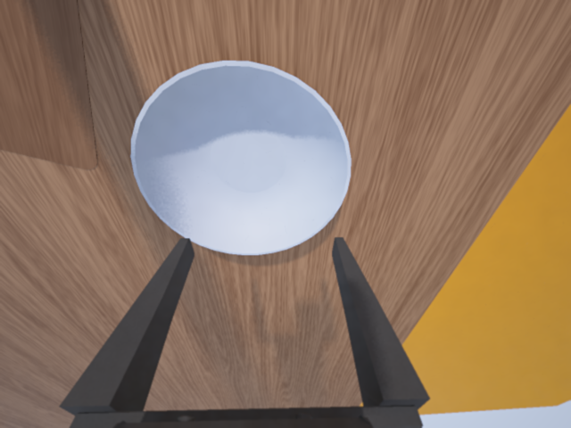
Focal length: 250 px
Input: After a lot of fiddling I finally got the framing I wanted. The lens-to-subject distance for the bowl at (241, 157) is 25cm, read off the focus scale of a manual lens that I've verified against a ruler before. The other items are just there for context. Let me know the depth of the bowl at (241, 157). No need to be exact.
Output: The camera depth at the bowl at (241, 157) is 25cm.
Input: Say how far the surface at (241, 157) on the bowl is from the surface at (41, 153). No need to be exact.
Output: The vector from the surface at (241, 157) on the bowl to the surface at (41, 153) has a length of 19cm.
